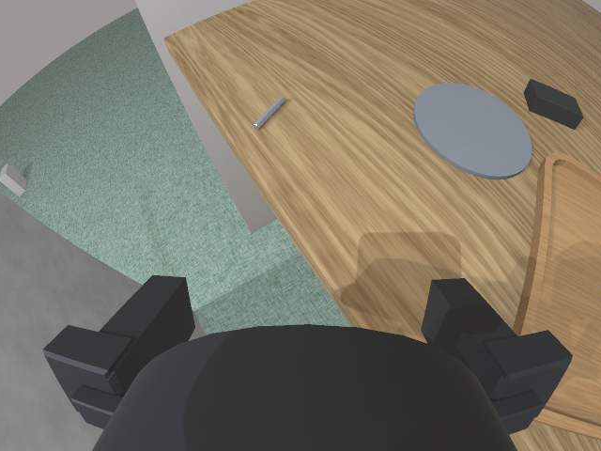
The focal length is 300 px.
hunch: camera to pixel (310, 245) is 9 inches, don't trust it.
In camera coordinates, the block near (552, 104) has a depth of 7 inches.
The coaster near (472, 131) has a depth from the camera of 7 inches.
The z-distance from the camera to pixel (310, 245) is 6 inches.
